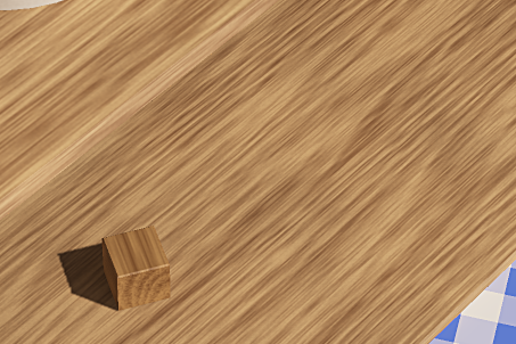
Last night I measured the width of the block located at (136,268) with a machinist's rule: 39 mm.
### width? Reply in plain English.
In reality, the block located at (136,268) is 39 mm wide.

